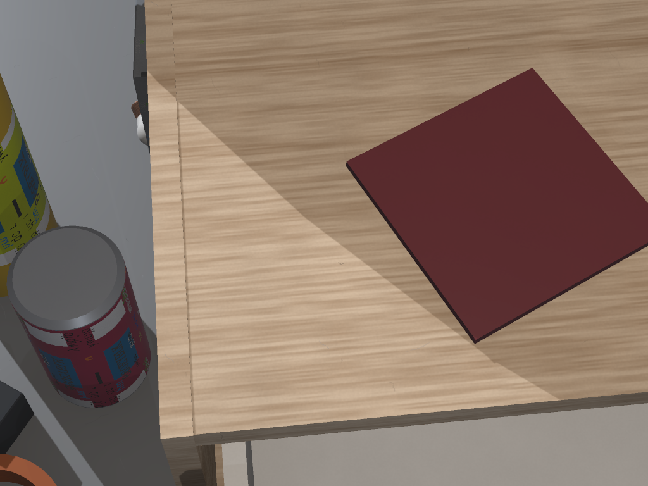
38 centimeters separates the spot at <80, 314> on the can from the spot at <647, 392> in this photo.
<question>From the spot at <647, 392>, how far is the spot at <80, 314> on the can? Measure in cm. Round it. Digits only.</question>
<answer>38</answer>
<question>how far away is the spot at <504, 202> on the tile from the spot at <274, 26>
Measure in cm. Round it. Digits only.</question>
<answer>12</answer>
